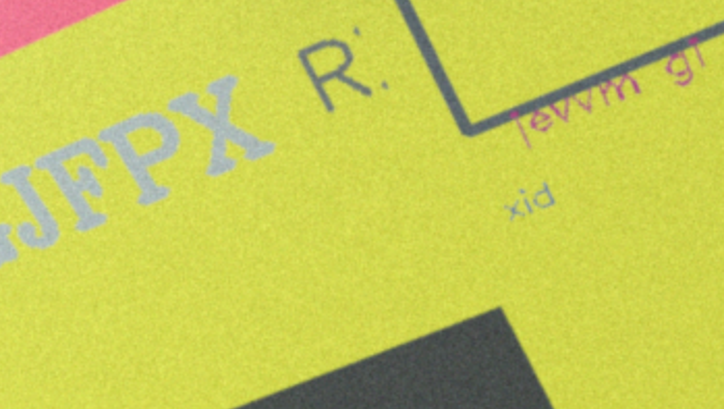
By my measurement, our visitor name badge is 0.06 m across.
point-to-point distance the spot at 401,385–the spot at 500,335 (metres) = 0.026
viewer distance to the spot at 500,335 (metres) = 0.359
